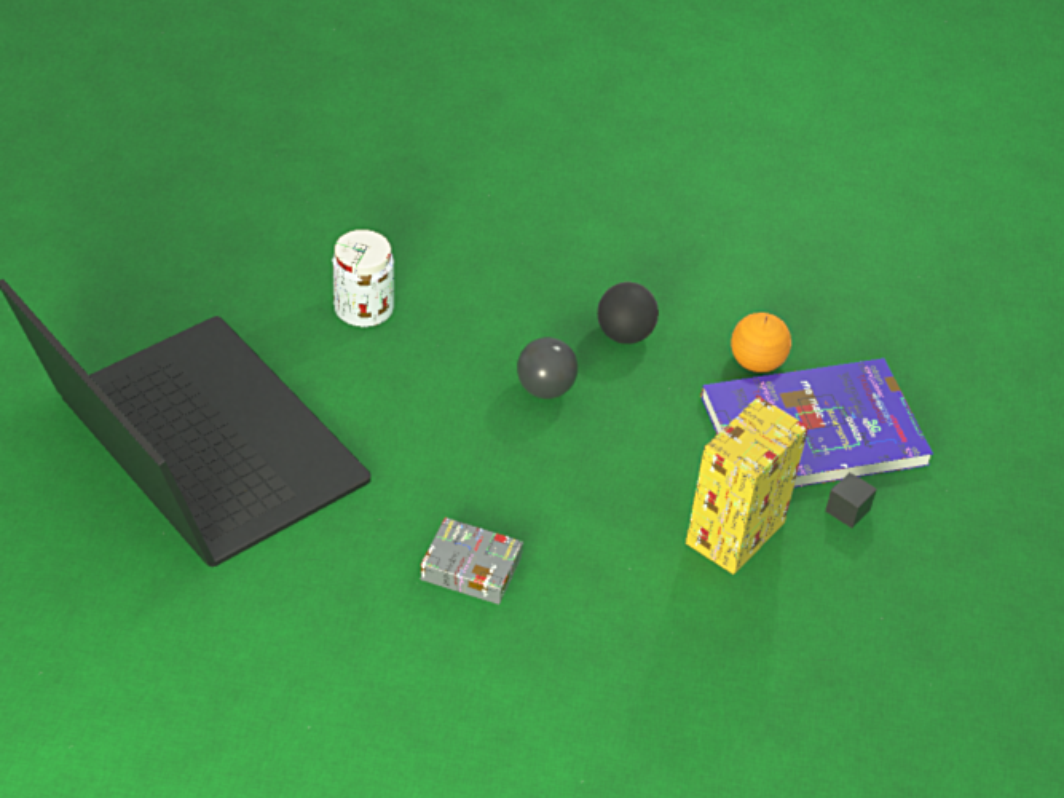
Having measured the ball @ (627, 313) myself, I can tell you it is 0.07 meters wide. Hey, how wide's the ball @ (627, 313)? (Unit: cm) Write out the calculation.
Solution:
Actual span = 7.0 cm, as given
No estimate is needed, so the answer is 7.0 cm.
